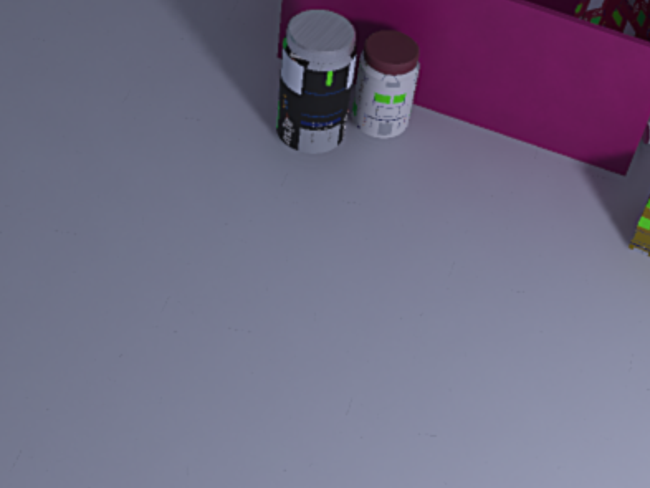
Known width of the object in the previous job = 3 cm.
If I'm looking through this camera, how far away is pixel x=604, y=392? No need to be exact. 108 cm.
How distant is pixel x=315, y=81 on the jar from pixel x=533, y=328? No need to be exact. 31 cm.
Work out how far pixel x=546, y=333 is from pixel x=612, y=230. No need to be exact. 16 cm.
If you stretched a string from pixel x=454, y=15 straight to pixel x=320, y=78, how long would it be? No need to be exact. 16 cm.
